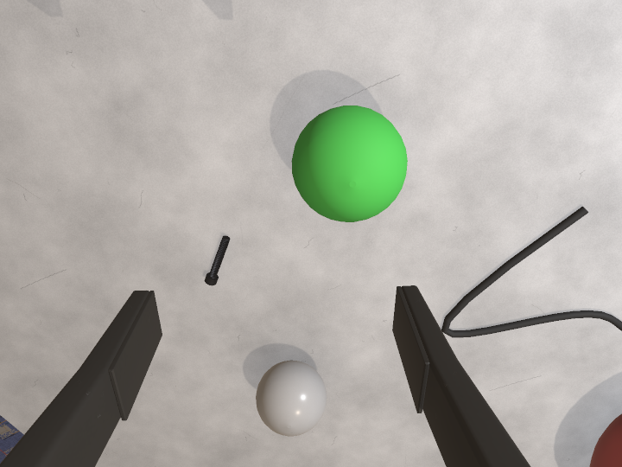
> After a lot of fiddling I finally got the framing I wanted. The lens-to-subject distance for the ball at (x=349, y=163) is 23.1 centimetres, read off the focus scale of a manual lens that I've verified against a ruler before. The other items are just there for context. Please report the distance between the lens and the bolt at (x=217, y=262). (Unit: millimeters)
328
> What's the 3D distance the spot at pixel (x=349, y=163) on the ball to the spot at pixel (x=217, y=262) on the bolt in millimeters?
144
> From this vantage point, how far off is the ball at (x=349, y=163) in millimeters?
231
